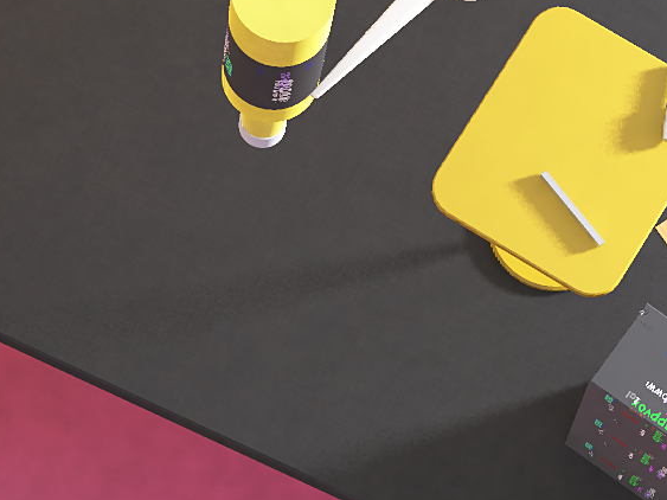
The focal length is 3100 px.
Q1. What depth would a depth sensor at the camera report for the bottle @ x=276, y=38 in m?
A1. 1.76 m

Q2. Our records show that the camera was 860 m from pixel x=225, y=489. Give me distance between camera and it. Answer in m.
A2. 860 m can't be right. It looks like about 2.92 m.

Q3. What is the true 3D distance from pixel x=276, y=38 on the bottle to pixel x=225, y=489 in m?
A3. 1.21 m

